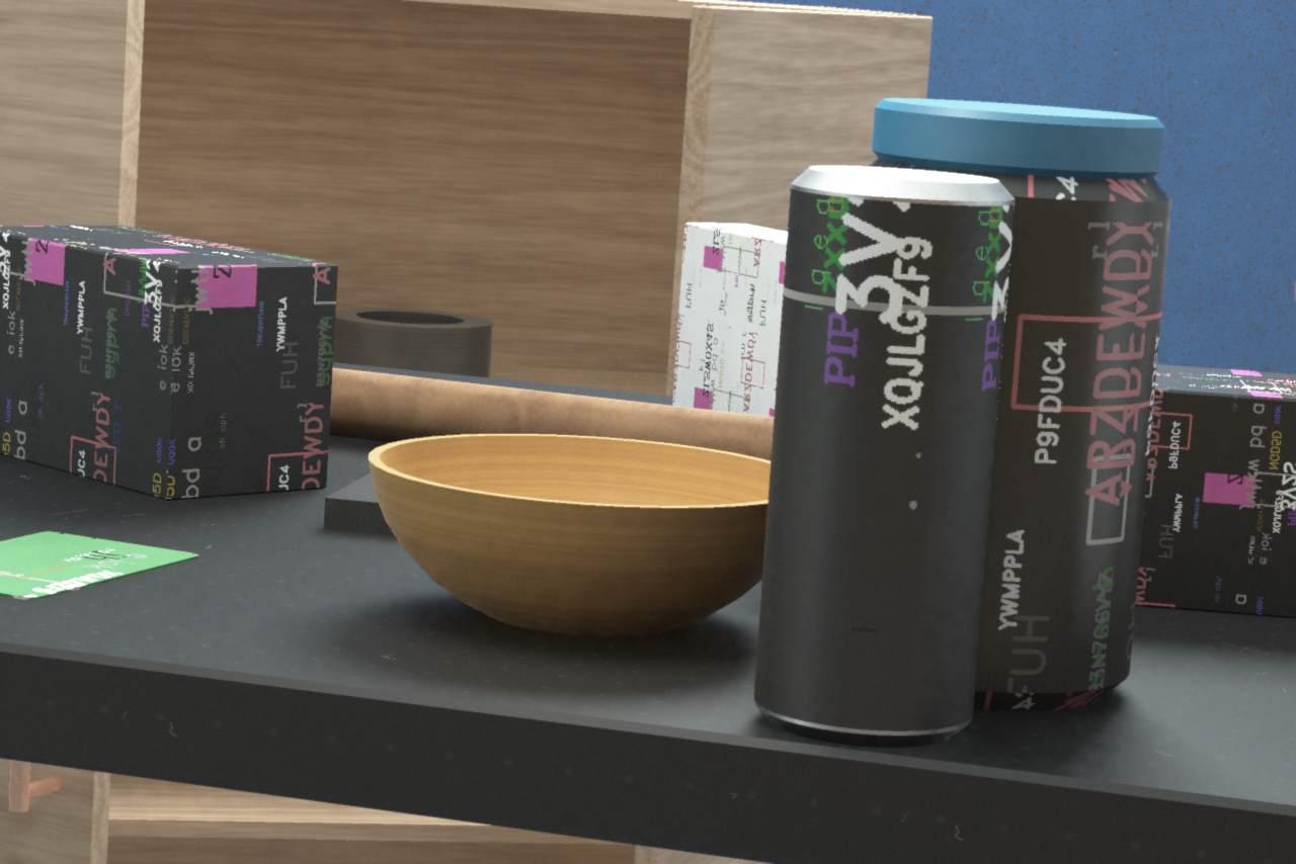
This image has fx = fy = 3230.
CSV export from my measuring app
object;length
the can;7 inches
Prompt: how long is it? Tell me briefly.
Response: According to the information above, 7 inches.

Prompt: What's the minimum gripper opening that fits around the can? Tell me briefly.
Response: 2.7 inches

